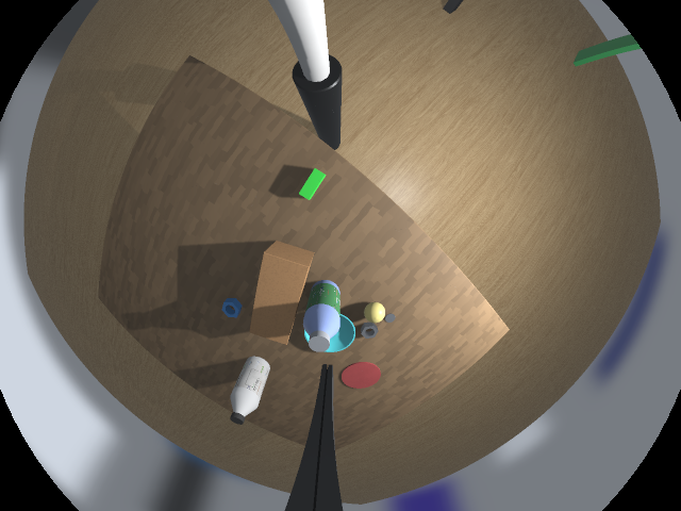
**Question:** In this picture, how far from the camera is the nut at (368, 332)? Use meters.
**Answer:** 0.481 metres.

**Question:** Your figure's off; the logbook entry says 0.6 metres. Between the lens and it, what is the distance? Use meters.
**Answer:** 0.6 metres.

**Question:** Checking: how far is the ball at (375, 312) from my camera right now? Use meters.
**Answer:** 0.53 metres.

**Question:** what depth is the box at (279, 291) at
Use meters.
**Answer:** 0.456 metres.

